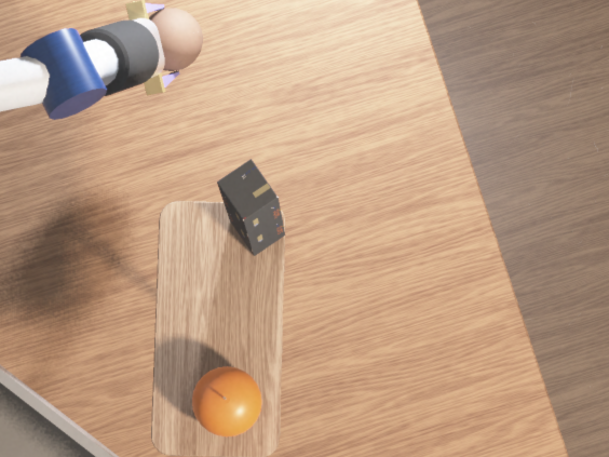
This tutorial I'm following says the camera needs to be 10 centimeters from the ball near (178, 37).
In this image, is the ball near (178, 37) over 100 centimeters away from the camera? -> Yes.
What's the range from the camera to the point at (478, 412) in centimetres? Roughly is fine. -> Around 232 centimeters.
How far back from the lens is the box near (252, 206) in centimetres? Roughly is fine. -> Around 189 centimeters.
